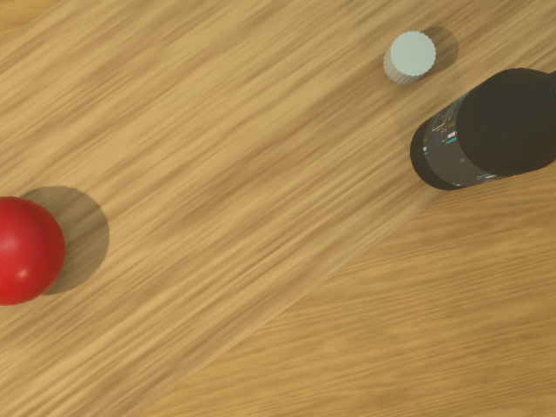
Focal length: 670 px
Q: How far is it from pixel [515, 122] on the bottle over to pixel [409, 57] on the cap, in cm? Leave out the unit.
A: 16.4
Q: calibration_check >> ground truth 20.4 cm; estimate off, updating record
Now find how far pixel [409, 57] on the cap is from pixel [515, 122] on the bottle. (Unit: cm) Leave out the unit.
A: 20.4
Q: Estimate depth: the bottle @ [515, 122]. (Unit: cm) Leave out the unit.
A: 43.9
